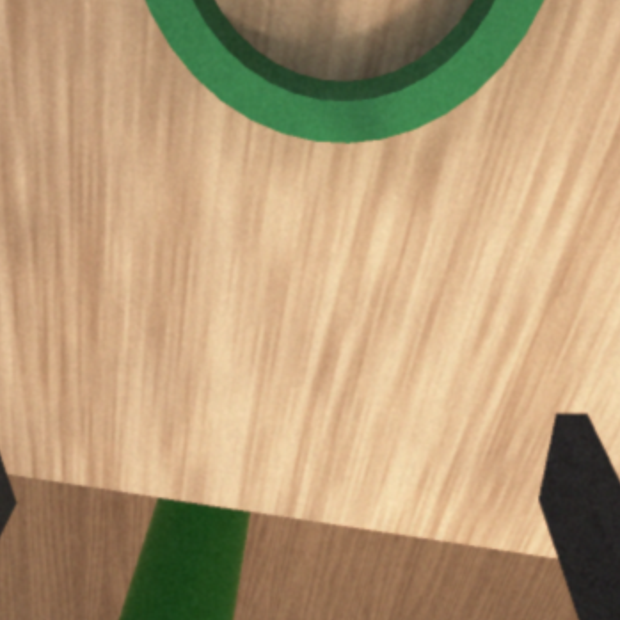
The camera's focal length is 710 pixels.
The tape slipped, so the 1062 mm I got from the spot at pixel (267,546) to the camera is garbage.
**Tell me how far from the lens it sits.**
1337 mm.

